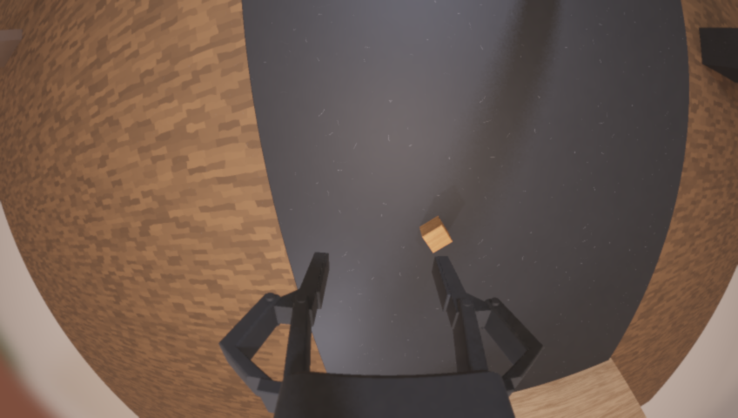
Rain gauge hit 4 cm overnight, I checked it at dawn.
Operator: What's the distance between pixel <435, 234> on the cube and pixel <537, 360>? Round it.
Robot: ~48 cm
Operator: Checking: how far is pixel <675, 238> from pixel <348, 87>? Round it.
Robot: ~234 cm
